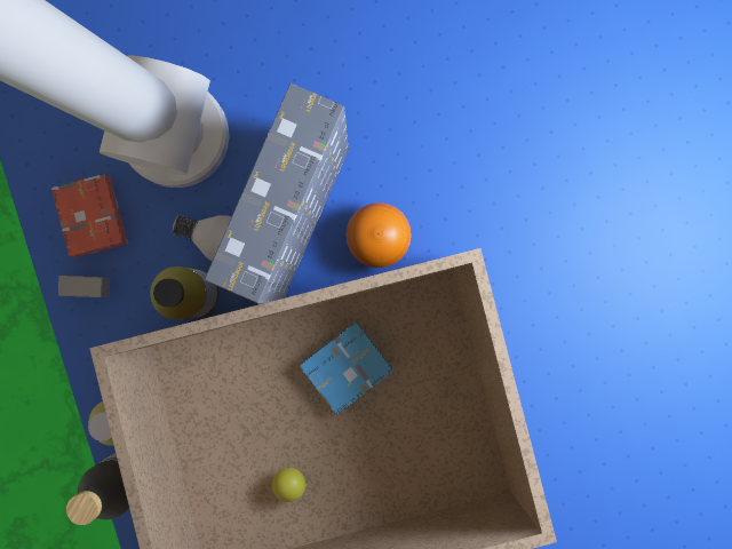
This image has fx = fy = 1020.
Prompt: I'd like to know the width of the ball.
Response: I'd put it at 3.7 cm.

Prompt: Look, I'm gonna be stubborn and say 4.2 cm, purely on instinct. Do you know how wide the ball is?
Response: Maybe 3.7 cm.

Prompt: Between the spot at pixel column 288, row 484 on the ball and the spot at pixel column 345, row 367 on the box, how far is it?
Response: About 15 cm, straight-line.

